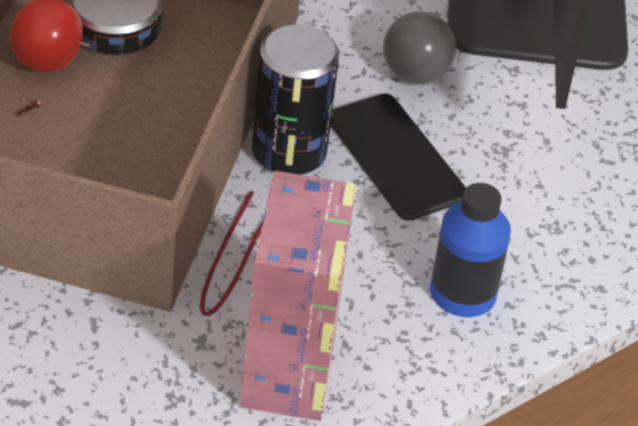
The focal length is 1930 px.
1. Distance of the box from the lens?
1.38 meters or so.
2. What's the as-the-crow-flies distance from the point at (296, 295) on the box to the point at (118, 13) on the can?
That's roughly 0.45 meters.
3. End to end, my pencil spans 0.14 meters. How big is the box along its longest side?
Estimated 0.19 meters.
